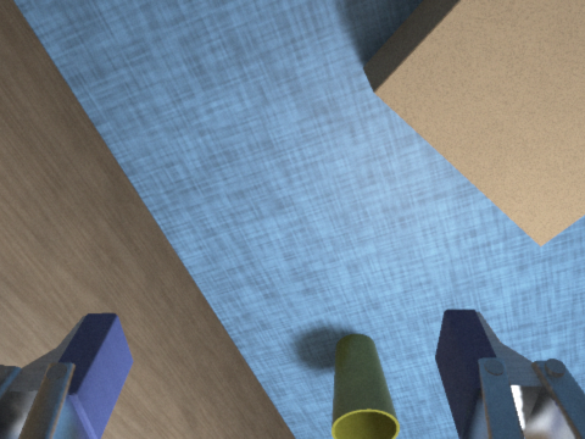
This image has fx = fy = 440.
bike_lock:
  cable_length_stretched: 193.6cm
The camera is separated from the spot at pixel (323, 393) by 56.6cm.
